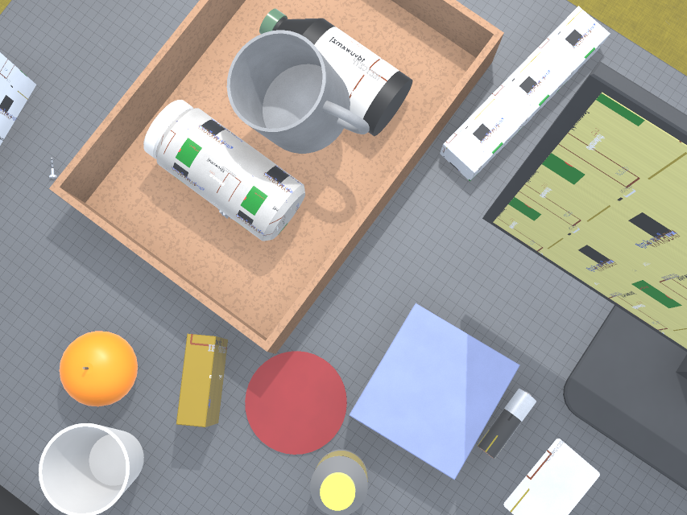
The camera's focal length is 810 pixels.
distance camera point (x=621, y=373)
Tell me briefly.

Roughly 797 mm from the viewpoint.

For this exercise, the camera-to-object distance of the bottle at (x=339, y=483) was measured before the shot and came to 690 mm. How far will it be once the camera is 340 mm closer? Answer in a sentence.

That would be 350 mm.

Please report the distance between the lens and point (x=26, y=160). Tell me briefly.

857 mm from the camera.

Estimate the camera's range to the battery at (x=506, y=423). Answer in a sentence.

The depth is 785 mm.

